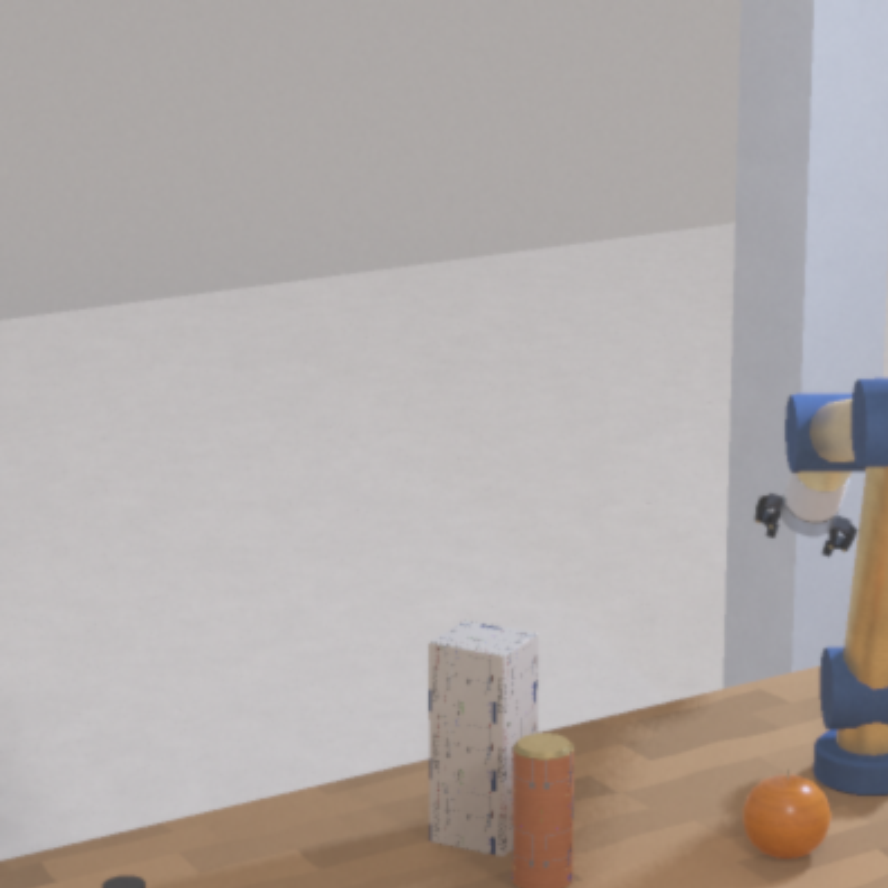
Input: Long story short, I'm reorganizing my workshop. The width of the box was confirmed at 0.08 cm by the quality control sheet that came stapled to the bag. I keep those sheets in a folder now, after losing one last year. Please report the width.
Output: I think there's been a mix-up: it looks like 0.08 m, not 0.08 cm.
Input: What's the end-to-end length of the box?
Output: 0.2 m
